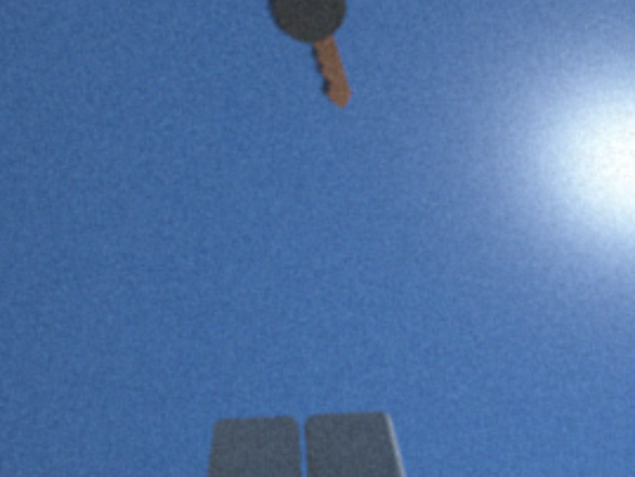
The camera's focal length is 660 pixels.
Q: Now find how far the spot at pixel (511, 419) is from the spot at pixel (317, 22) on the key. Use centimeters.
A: 16.6
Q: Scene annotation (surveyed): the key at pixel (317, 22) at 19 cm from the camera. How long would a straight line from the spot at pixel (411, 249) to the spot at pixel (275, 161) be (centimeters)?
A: 5.5
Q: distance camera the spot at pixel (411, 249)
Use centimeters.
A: 22.4
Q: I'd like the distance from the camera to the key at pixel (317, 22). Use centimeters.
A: 19
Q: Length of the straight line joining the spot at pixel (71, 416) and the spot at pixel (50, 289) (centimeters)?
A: 5.4
